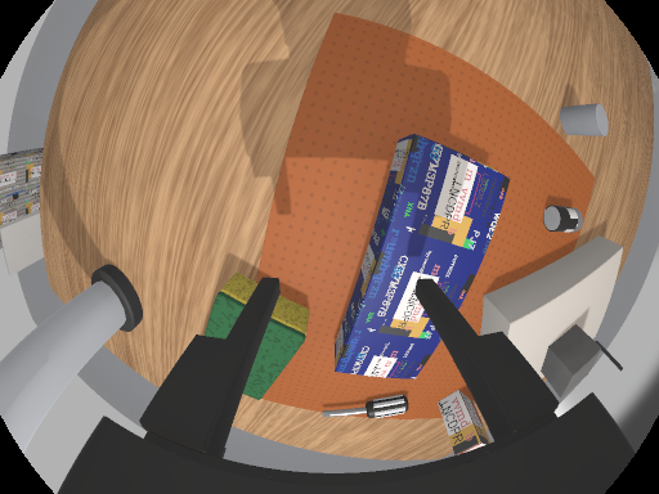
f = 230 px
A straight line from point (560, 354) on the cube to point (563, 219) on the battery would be 14.6 centimetres long.
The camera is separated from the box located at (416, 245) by 13.6 centimetres.
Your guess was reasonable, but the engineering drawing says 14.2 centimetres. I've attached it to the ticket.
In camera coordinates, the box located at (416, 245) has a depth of 14.2 centimetres.
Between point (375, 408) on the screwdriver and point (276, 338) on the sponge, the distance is 17.7 centimetres.
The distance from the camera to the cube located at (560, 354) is 14.4 centimetres.
